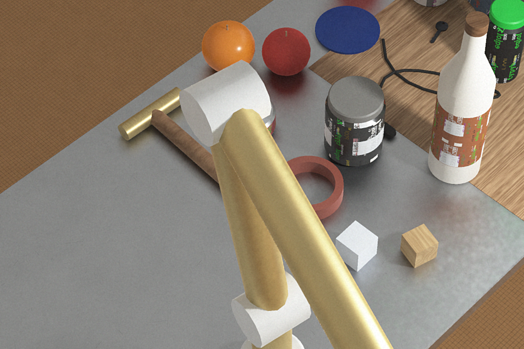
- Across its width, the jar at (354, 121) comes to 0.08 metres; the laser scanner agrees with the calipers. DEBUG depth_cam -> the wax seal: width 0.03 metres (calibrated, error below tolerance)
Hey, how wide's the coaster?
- 0.1 metres
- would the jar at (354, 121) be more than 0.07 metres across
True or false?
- true
